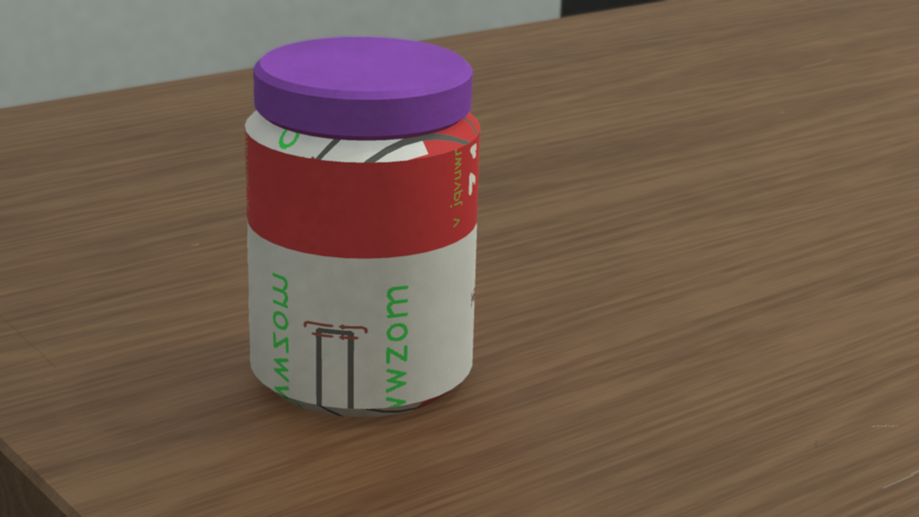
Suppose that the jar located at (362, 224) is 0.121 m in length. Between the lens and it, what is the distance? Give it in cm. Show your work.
True size ~ 12.1 cm, as given
Opposite edges: (362, 37), (362, 416)
Size in pixels = 416 - 37 = 379 px
Focal length ~ 1670 px
Distance from the camera = focal length * true size / size in pixels = 1670 * 12.1 / 379 = 53.3 cm
